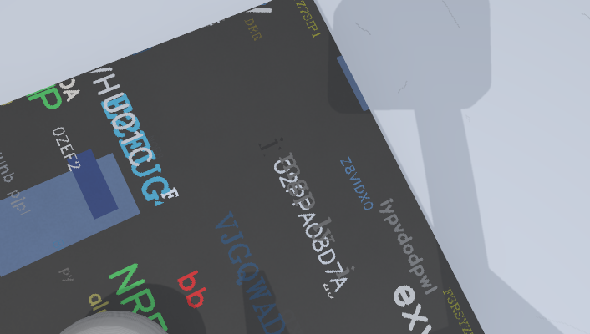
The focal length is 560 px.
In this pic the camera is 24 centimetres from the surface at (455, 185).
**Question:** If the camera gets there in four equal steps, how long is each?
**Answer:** 6 centimetres

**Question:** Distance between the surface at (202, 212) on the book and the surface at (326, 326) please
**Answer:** 6.2 centimetres

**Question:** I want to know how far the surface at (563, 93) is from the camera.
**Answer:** 25.6 centimetres

